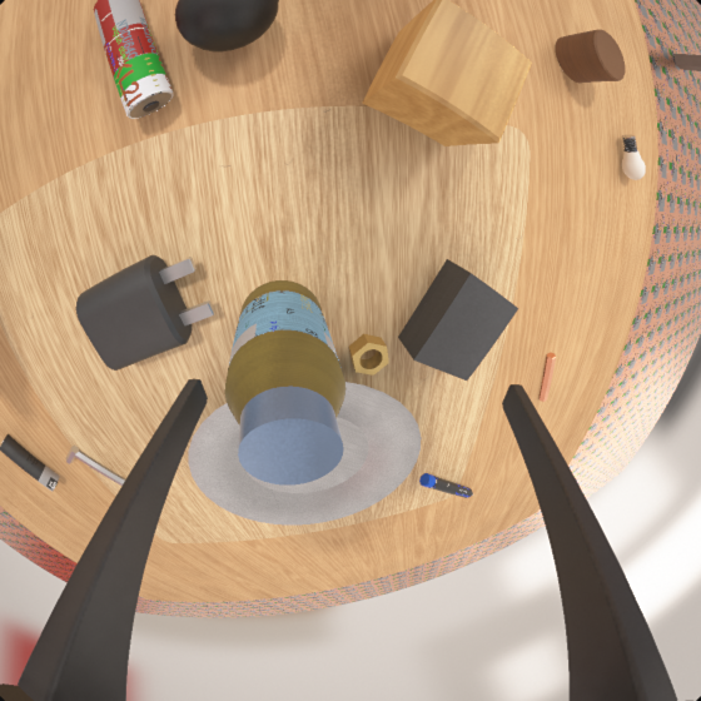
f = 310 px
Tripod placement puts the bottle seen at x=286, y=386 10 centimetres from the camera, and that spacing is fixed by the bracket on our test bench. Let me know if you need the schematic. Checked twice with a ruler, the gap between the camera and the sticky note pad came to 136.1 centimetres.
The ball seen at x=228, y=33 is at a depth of 6.8 centimetres.
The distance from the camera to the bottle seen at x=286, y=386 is 10 centimetres.
